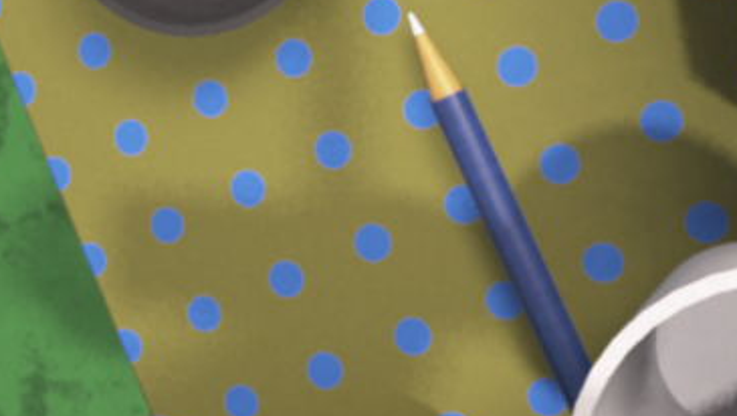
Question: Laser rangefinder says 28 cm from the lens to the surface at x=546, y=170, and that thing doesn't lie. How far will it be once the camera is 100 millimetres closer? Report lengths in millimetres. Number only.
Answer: 180

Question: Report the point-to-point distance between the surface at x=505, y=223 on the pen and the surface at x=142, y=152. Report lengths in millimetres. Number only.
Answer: 114

